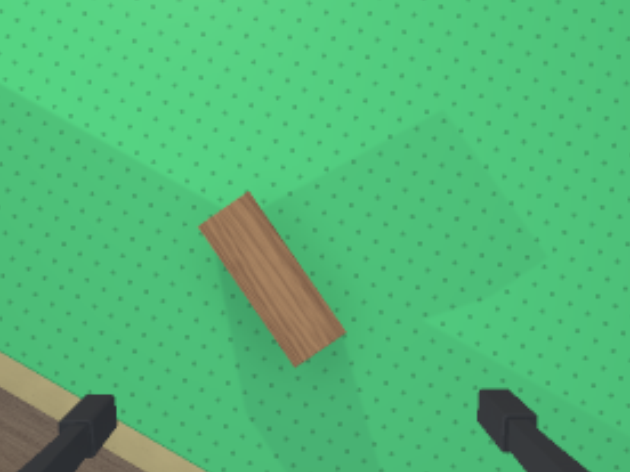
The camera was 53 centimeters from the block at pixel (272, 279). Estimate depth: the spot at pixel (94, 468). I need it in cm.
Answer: 161.6 centimeters
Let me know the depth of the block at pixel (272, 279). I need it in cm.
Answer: 53 centimeters
